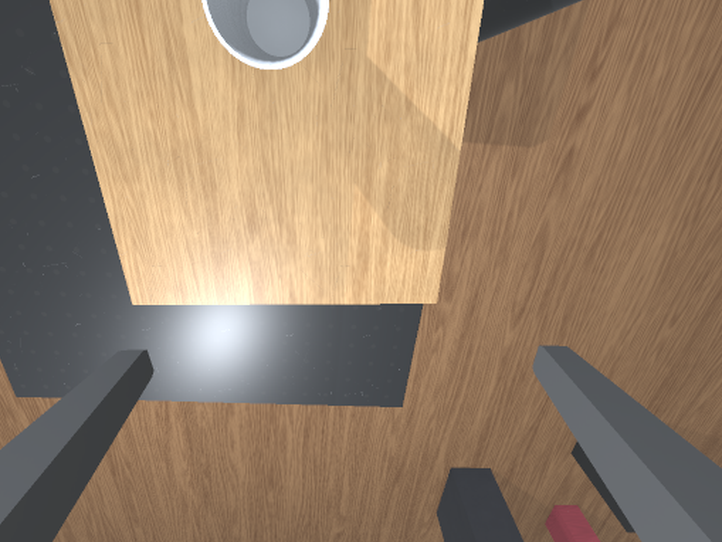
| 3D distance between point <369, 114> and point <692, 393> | 207.2 cm |
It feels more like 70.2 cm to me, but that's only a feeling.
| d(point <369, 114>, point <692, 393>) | 207.2 cm |
